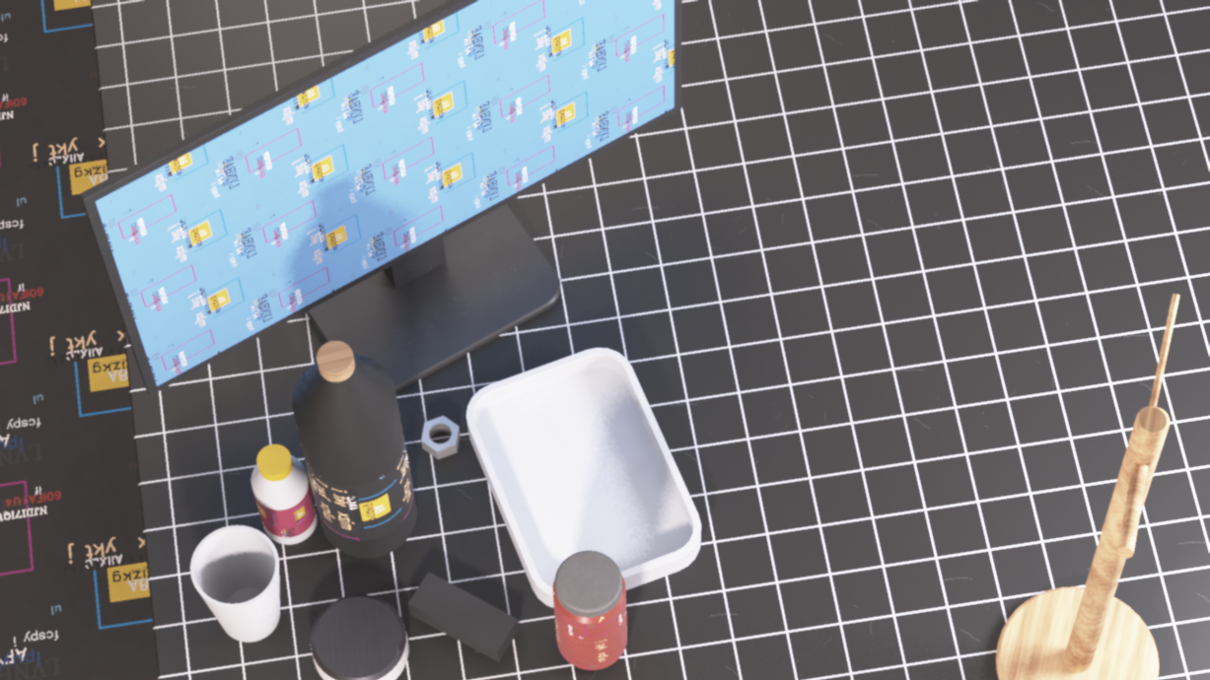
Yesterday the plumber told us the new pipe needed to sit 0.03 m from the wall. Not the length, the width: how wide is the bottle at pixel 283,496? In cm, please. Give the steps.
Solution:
Depth ≈ 271.6 cm
Endpoints: (257, 501), (309, 486)
Apparent size = √((309 − 257)² + (501 − 486)²) = 54 px
Focal length ≈ 3090 px
Real size = depth × apparent size ÷ focal length = 271.6 × 54 ÷ 3090 = 4.7 cm
